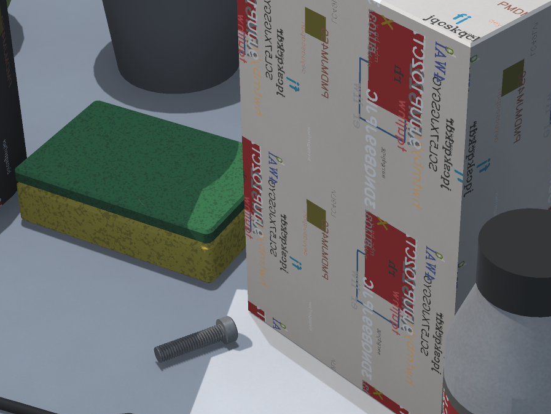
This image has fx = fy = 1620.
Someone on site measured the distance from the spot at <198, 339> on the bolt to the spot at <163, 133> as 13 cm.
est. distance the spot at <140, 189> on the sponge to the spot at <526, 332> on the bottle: 27 cm
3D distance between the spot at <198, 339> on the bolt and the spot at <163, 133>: 13 cm
